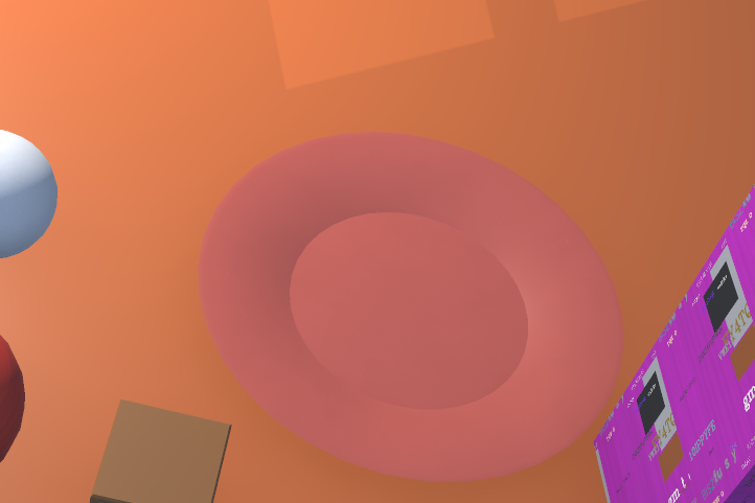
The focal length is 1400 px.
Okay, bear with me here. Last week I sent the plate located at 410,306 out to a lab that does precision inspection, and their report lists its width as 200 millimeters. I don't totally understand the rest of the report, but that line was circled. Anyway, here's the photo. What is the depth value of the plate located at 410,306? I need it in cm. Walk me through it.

Actual size ≈ 20.0 cm (given)
Edge pixels: (203, 237), (617, 375)
Size in the image = √((617 − 203)² + (375 − 237)²) = 436 px
Distance = focal length × actual size / size in the image = 1400 × 20.0 / 436 = 64.2 cm
